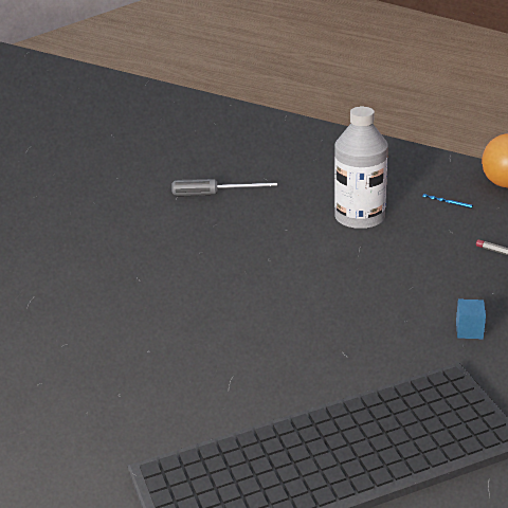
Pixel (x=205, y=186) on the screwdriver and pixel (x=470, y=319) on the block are 17.8 in apart.
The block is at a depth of 40.3 in.
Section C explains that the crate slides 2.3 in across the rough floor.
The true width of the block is 1.2 in.
